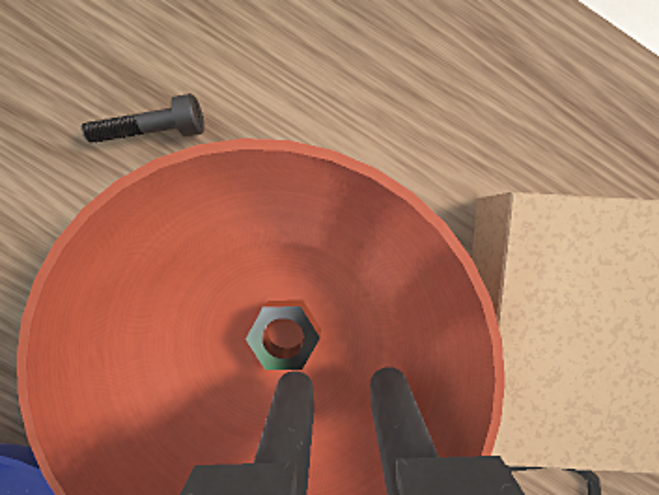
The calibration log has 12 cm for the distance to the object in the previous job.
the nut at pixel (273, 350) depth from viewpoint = 15 cm
